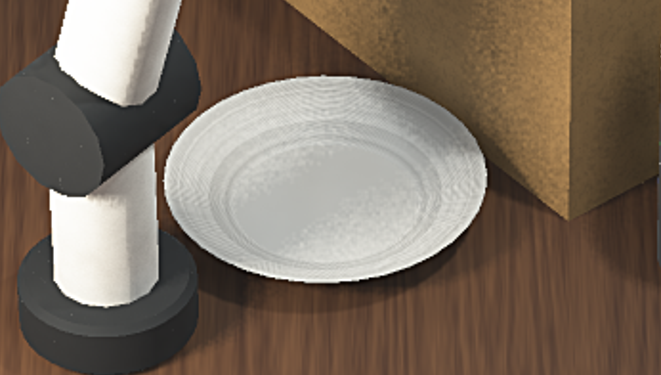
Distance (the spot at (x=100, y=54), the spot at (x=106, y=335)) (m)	0.18
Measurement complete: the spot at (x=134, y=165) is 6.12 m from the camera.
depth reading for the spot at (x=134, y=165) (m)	6.12
